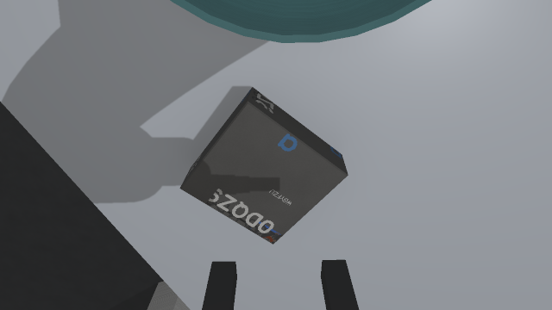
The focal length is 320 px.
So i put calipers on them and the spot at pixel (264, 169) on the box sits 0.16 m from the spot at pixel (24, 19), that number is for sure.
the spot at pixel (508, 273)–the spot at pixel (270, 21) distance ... 0.28 m.
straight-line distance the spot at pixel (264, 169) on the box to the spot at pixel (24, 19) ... 0.16 m.
